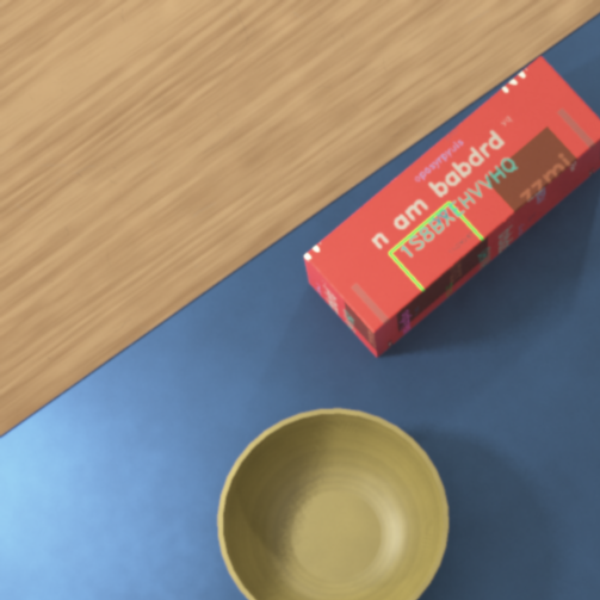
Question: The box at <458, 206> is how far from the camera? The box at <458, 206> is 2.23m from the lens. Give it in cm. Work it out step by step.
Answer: Depth = 223.0 cm (your figure)
There's nothing to calculate: the depth is 223.0 cm.
